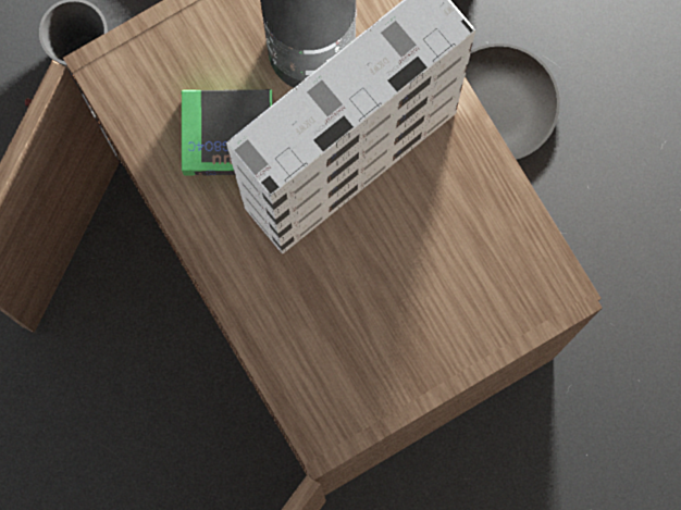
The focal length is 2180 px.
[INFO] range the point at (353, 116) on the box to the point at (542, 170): 77 cm
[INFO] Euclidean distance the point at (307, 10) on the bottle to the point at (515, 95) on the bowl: 70 cm
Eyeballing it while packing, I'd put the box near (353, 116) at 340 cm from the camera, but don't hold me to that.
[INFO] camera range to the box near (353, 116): 159 cm
